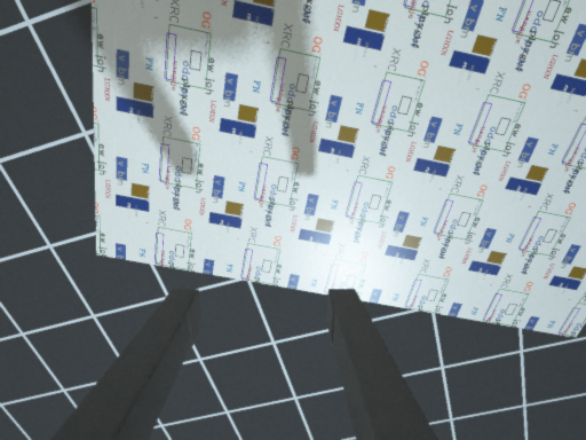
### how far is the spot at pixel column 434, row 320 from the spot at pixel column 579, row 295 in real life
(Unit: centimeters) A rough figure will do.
9 cm.

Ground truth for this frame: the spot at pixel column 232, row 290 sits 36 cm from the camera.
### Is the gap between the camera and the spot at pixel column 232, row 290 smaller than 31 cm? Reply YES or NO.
NO.

